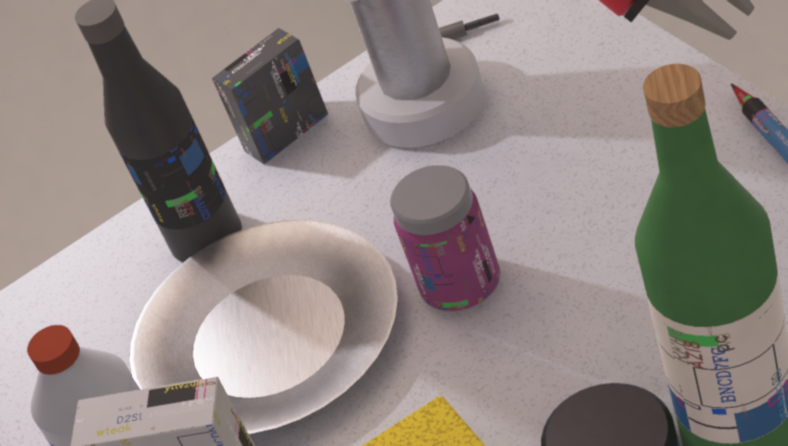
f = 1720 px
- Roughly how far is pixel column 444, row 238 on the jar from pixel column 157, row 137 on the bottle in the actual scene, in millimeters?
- 229 millimeters
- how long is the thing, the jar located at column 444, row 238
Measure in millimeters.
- 105 millimeters
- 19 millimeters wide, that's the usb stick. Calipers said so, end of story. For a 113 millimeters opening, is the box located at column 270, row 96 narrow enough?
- Yep
